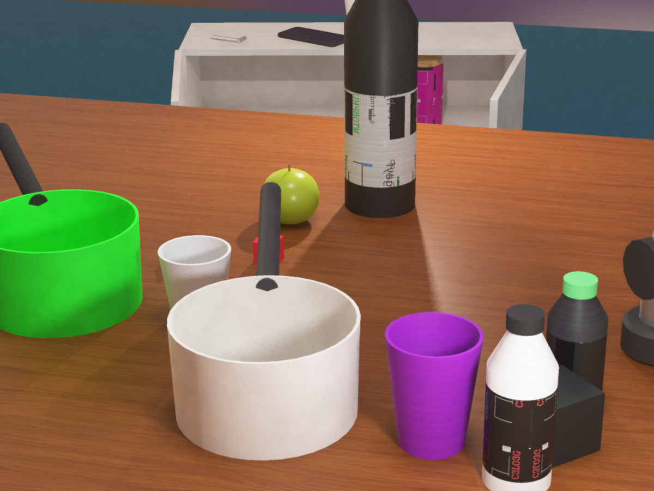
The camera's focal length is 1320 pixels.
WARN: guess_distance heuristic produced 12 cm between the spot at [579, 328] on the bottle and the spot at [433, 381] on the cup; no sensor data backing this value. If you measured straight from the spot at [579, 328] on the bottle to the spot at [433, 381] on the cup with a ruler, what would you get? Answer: The segment joining the spot at [579, 328] on the bottle and the spot at [433, 381] on the cup has a length of 15.7 cm.
